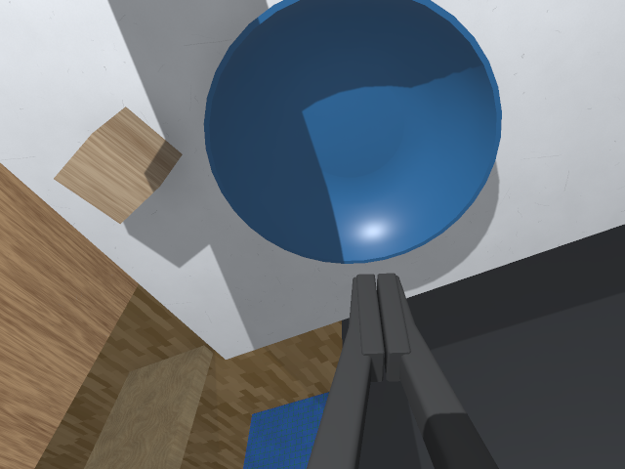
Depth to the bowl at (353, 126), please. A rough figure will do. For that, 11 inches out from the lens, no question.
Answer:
11 inches
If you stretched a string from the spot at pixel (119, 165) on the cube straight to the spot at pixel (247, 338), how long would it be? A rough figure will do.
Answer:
10 inches
